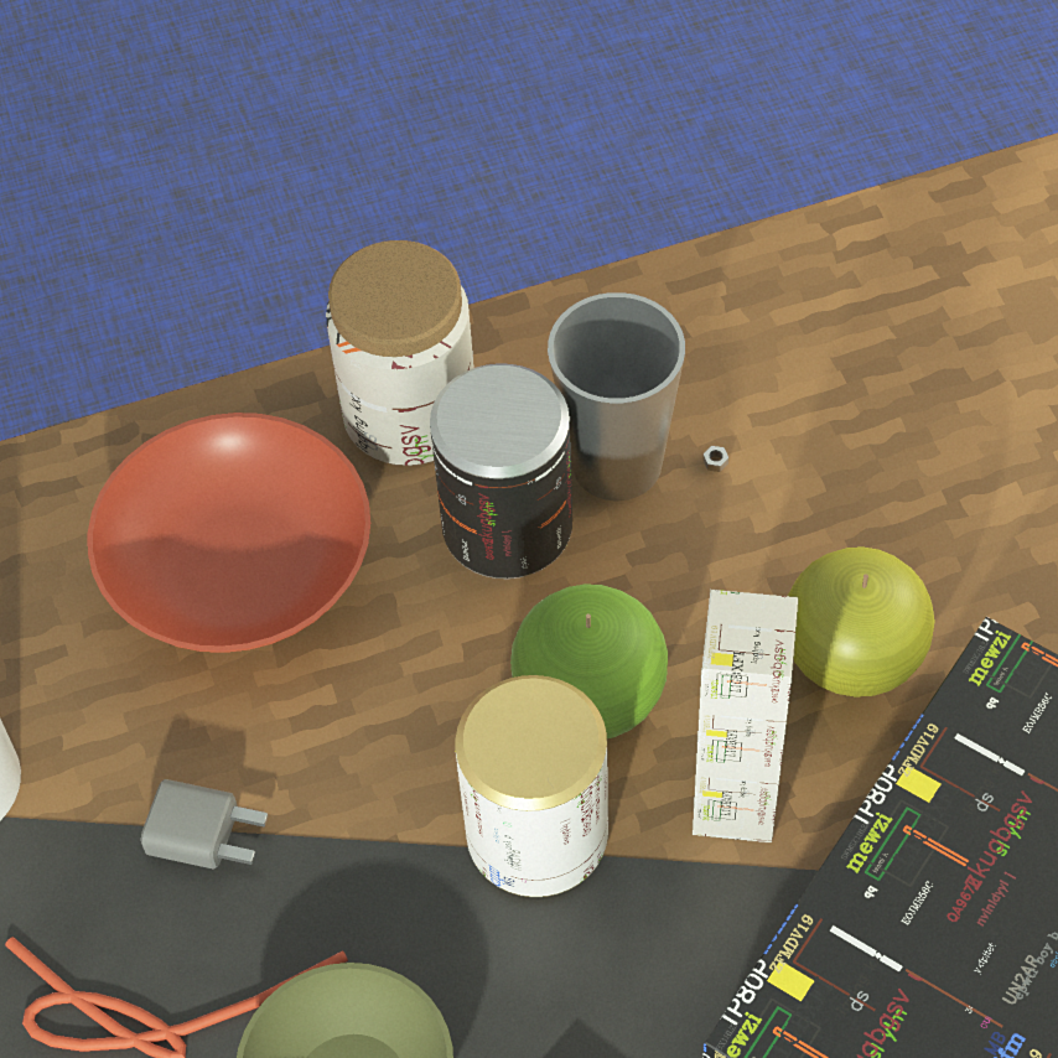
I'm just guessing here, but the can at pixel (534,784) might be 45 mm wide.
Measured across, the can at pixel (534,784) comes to 71 mm.
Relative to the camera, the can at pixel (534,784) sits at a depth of 1160 mm.
